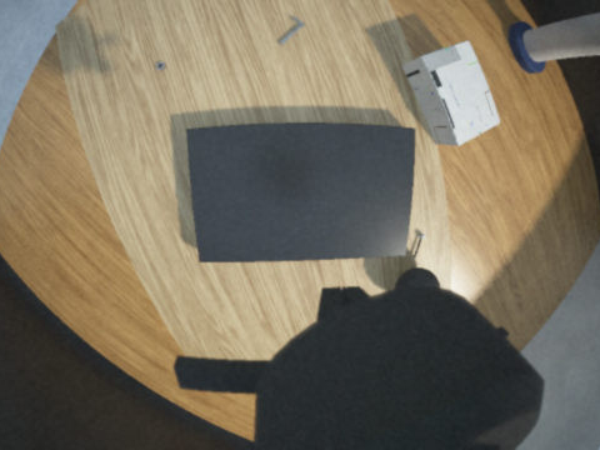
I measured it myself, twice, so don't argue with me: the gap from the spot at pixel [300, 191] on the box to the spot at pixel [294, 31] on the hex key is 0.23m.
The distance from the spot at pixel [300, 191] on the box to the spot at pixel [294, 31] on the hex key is 0.23m.
